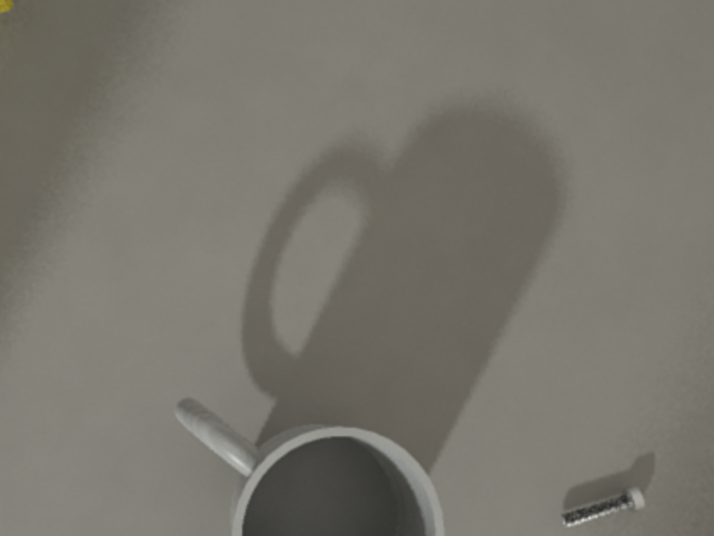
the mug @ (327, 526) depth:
377 mm.
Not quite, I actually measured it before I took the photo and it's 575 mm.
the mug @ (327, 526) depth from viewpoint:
575 mm.
